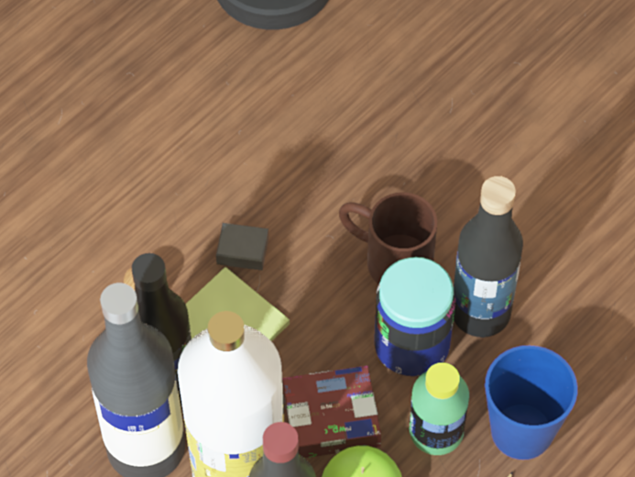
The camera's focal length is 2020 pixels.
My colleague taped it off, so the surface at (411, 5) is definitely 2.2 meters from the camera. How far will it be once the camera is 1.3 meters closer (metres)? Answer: 0.9 meters
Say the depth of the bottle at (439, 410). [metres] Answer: 1.86 meters
